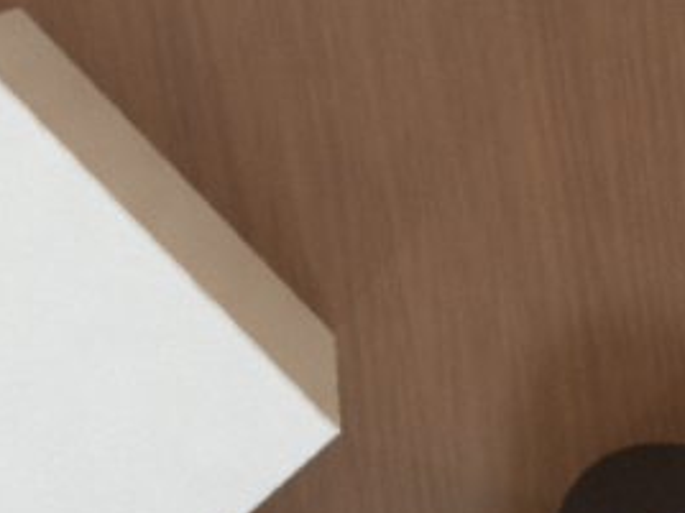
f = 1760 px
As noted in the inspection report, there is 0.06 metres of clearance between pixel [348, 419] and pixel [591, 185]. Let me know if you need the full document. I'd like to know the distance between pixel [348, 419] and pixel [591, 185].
I'll go with the given 0.06 metres.

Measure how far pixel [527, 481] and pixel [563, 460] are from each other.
0.007 metres

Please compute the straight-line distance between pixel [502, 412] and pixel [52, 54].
I get 0.102 metres.

